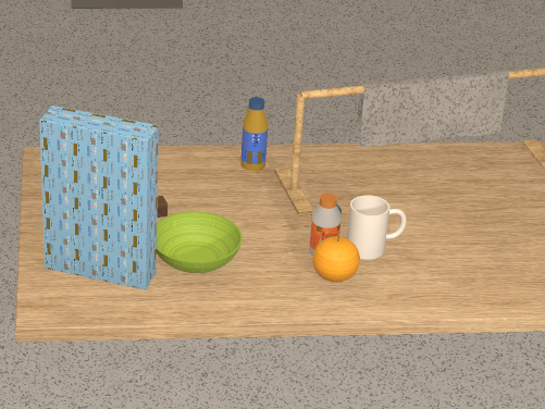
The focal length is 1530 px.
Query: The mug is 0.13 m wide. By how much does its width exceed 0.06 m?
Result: 0.07 m
